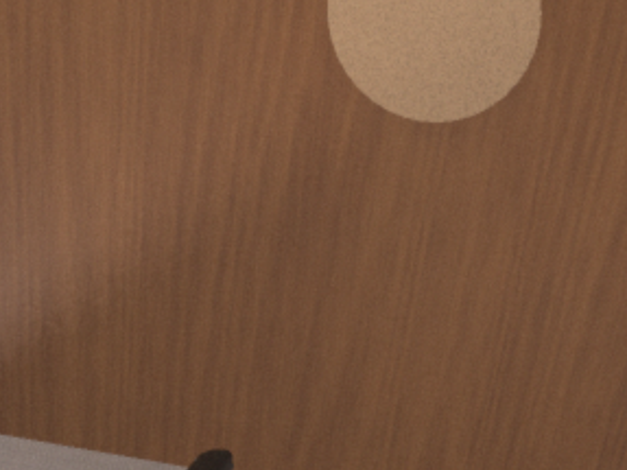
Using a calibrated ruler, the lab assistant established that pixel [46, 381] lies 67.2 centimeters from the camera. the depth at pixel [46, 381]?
67.2 centimeters

